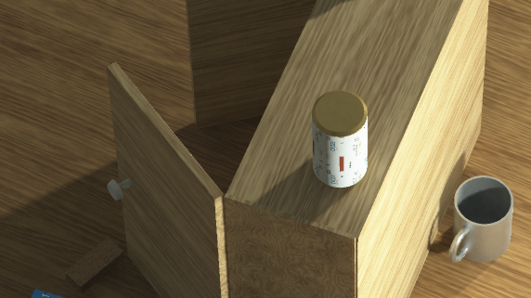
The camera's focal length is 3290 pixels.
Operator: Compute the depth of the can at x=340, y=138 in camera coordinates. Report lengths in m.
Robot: 3.88 meters.
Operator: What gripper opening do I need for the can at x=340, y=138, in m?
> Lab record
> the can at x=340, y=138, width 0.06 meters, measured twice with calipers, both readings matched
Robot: 0.06 meters.
